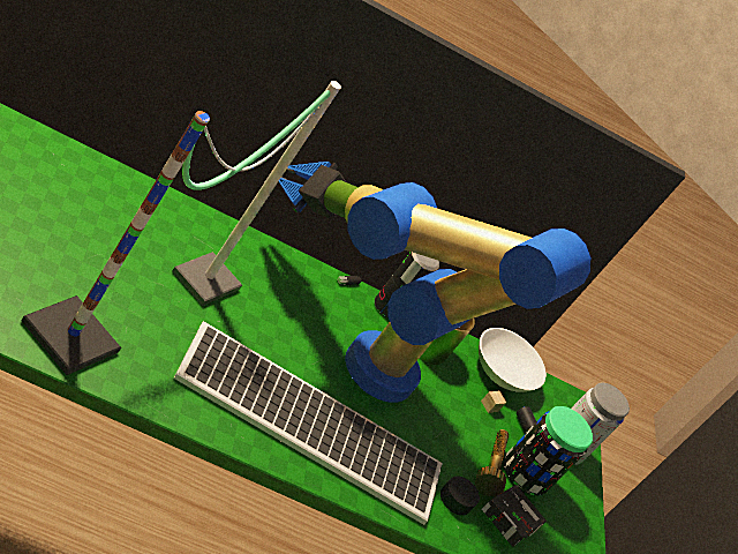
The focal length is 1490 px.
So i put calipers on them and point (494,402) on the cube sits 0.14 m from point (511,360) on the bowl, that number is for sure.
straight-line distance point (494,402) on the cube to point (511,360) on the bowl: 0.14 m.
